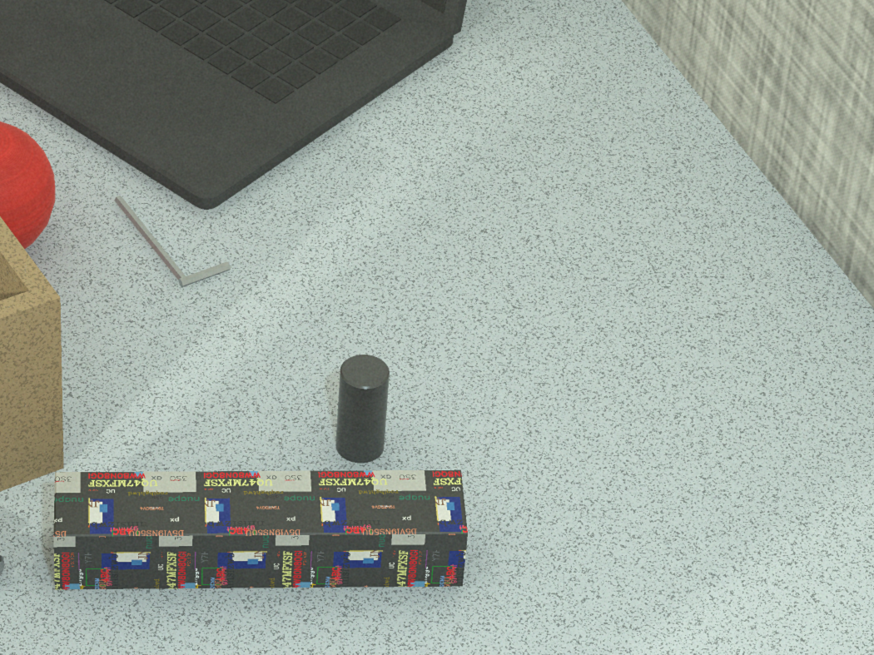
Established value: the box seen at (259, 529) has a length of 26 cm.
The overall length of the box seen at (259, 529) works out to 26 cm.
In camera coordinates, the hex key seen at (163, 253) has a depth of 237 cm.
